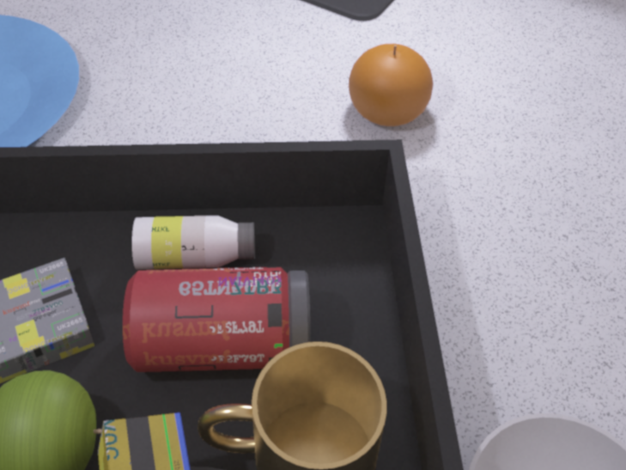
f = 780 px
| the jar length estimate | 13cm. |
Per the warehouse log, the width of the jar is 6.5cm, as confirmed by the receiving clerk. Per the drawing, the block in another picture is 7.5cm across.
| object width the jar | 6.5cm. |
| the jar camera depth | 50.4cm. |
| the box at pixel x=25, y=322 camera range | 54.4cm. |
